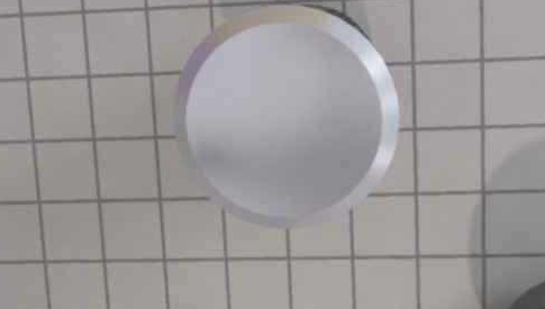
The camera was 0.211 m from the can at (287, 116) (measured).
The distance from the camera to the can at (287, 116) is 0.211 m.
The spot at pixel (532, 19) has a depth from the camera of 0.36 m.
